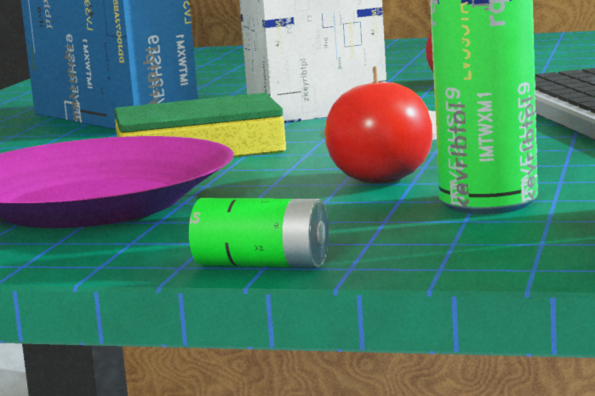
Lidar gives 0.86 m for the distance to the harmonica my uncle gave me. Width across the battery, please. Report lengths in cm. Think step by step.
Depth ≈ 65.9 cm
Edges: (258, 265), (259, 199)
Size in the image = √((259 - 258)² + (265 - 199)²) = 66 px
Focal length ≈ 1380 px
Real size = depth × size in the image / focal length = 65.9 × 66 / 1380 = 3.2 cm
